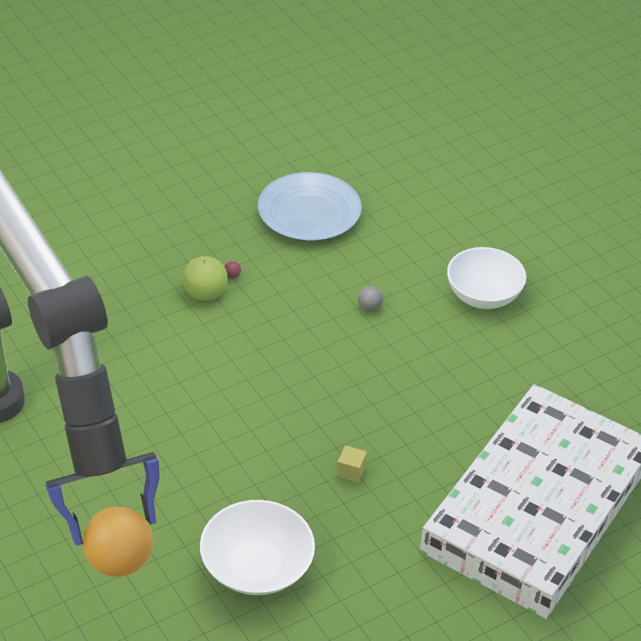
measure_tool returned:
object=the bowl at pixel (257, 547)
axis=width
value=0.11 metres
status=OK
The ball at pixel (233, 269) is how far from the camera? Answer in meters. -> 1.74 metres
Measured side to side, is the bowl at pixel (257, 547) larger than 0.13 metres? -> no
